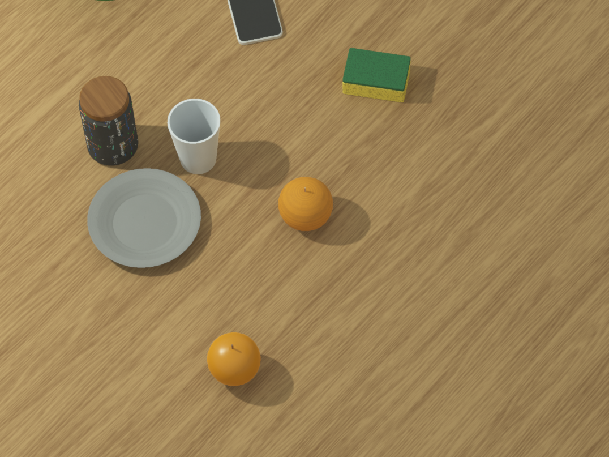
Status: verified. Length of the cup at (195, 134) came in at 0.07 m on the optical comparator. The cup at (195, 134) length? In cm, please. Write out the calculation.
Actual span ≈ 7.0 cm (as stated)
So the length is 7.0 cm.
